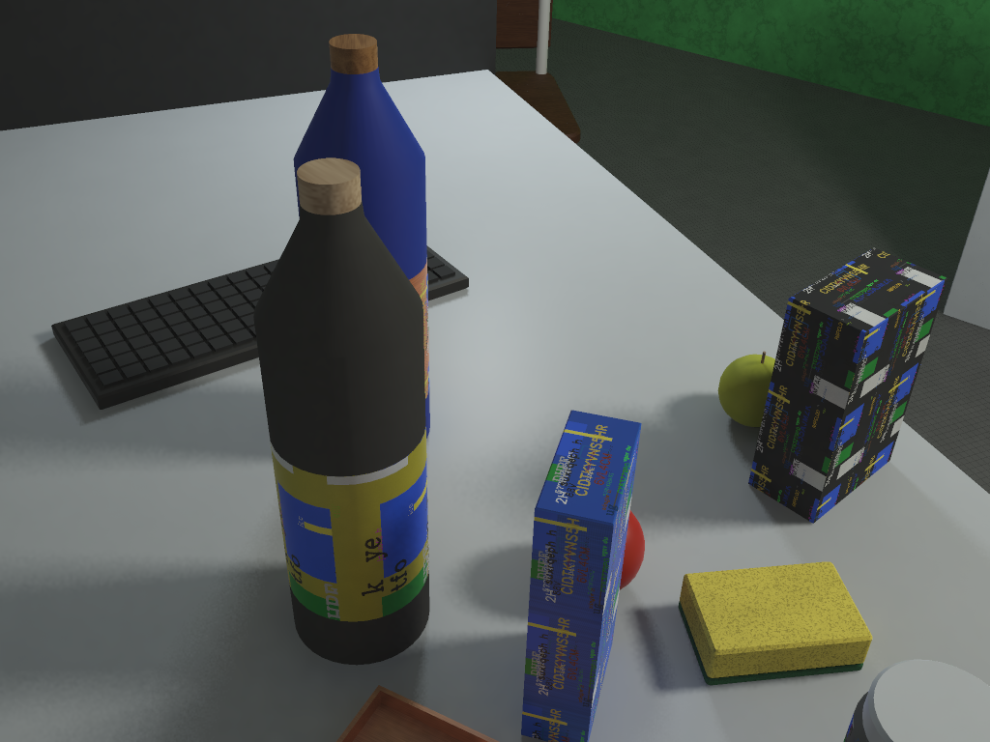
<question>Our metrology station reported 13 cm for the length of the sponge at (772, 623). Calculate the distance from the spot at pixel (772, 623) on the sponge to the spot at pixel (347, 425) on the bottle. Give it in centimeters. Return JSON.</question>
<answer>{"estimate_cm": 36}</answer>
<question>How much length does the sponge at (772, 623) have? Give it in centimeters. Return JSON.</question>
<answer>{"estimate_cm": 13}</answer>
